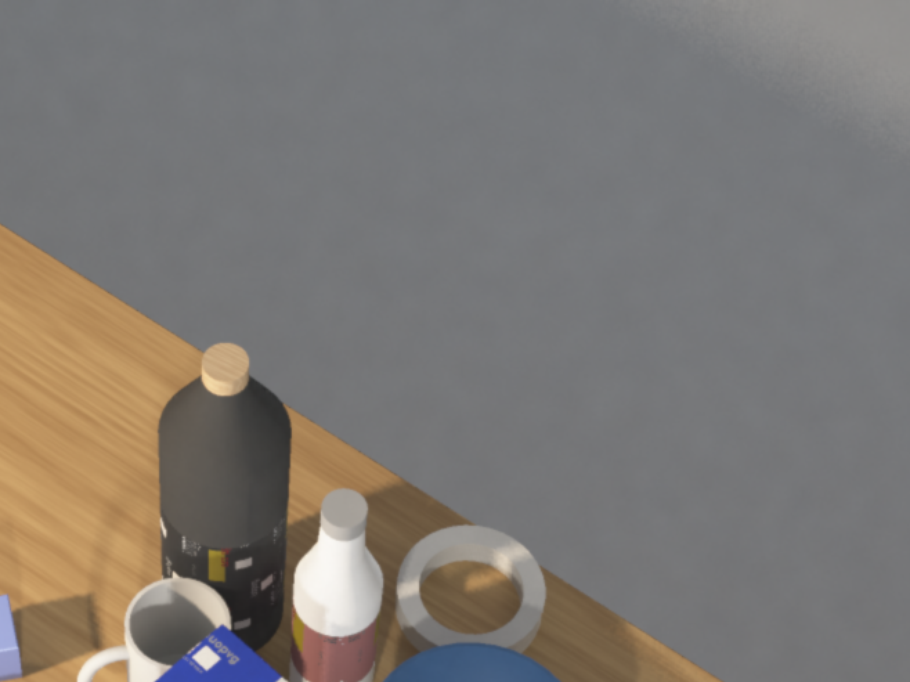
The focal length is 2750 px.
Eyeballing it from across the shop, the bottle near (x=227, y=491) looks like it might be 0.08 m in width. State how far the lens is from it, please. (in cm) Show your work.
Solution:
Actual size ≈ 8.6 cm
Opposite edges: (159, 497), (288, 497)
Size in the image = 288 - 159 = 129 px
Distance = focal length * actual size / size in the image = 2750 * 8.6 / 129 = 183.3 cm
